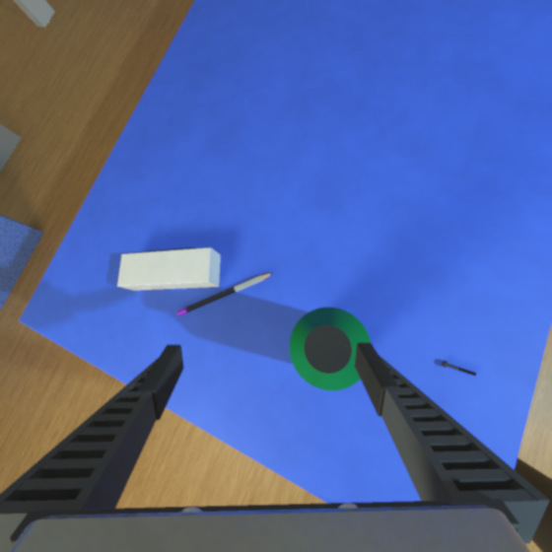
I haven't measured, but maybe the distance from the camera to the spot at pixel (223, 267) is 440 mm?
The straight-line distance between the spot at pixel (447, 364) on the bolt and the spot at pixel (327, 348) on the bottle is 213 mm.
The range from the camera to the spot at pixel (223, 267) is 399 mm.
